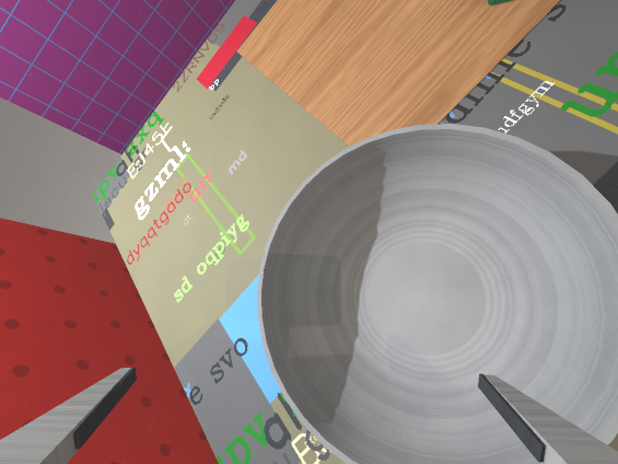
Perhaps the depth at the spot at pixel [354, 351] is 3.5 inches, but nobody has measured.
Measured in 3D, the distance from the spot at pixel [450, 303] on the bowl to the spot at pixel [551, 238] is 2.5 inches.
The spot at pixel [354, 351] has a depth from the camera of 8.3 inches.
